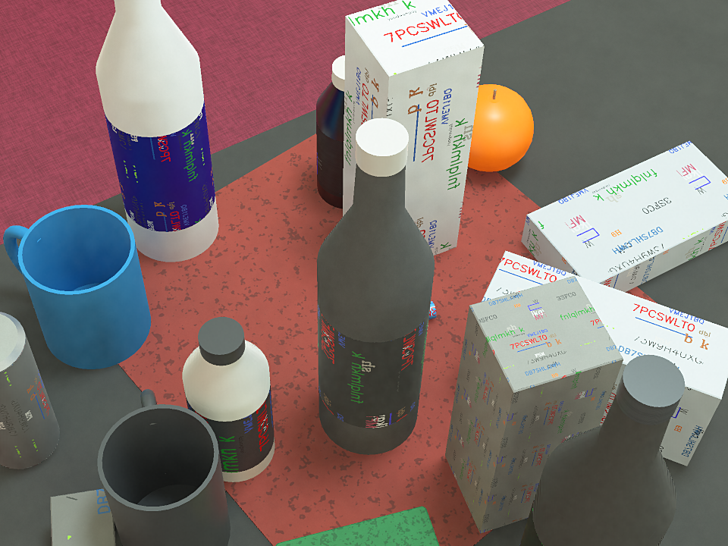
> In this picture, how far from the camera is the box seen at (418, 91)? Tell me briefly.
About 821 mm.
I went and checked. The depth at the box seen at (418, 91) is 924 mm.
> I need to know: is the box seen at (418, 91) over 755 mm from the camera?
Yes.
